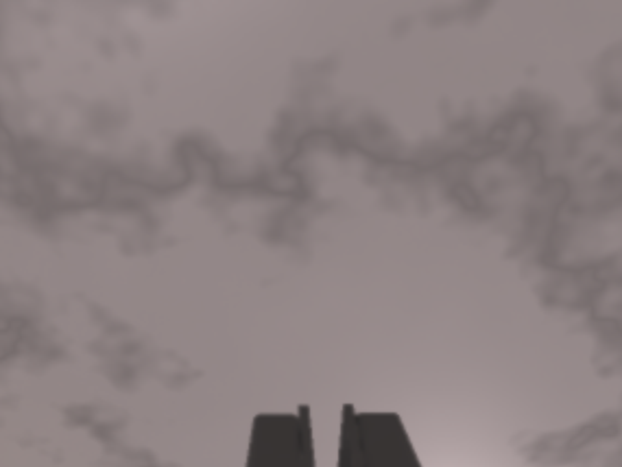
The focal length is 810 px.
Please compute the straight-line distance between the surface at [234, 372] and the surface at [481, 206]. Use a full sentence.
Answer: As the crow flies, the surface at [234, 372] to the surface at [481, 206] is 0.047 m.
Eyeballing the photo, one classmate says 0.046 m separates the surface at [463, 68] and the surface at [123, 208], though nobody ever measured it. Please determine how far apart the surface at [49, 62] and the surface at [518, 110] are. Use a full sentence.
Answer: Measured point to point, the surface at [49, 62] and the surface at [518, 110] are 0.061 m apart.
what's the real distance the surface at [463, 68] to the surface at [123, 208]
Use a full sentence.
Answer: In the real scene, the surface at [463, 68] and the surface at [123, 208] are separated by 0.05 m, point to point.
